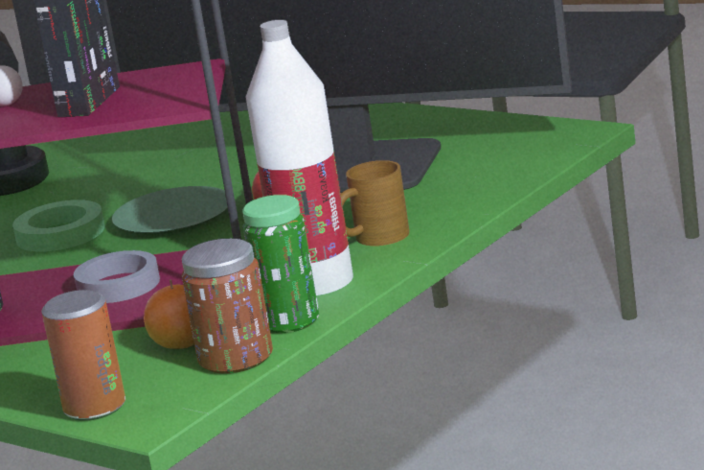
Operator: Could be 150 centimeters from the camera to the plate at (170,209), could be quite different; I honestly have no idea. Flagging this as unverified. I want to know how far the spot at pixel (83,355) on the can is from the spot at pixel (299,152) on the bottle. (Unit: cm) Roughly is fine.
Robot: approximately 36 centimeters
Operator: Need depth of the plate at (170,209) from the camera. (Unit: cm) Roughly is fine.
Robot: approximately 270 centimeters
